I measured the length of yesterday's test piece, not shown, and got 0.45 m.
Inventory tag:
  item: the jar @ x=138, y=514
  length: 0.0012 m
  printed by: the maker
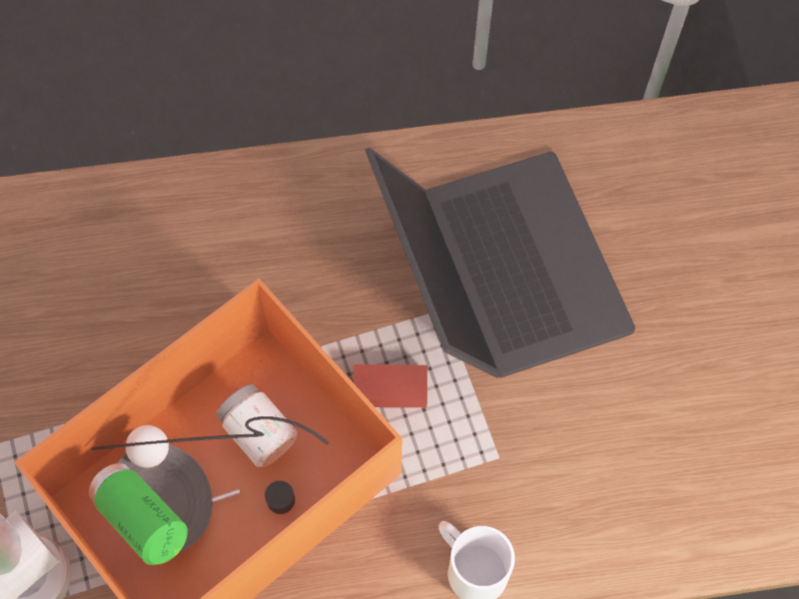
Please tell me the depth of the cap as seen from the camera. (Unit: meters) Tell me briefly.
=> Roughly 1.79 m.
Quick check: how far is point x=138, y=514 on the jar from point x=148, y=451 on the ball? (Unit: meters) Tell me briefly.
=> roughly 0.12 m
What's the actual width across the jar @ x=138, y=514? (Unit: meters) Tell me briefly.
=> Close to 0.07 m.
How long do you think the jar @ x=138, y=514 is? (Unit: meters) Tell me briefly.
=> 0.0012 m can't be right. It looks like about 0.15 m.
